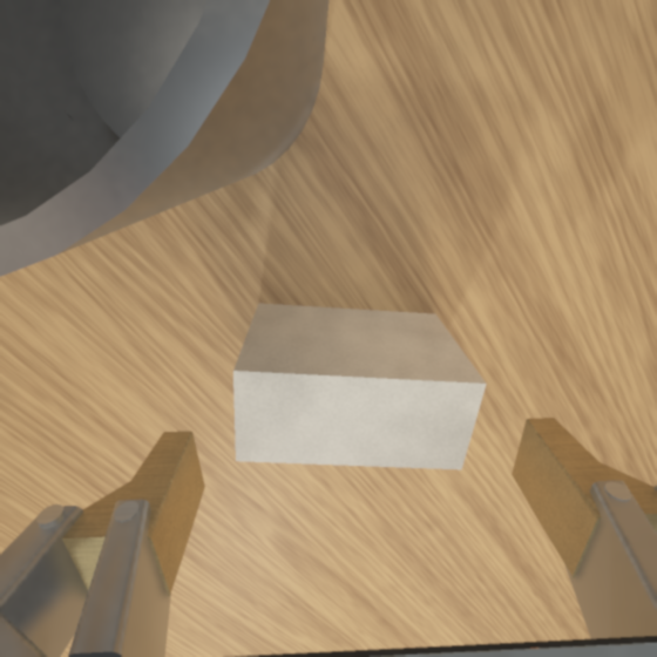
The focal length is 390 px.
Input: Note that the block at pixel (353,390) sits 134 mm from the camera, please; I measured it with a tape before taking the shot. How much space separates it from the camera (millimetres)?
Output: 134
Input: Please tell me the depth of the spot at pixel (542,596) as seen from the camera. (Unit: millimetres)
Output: 289
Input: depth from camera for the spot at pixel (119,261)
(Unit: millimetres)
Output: 176
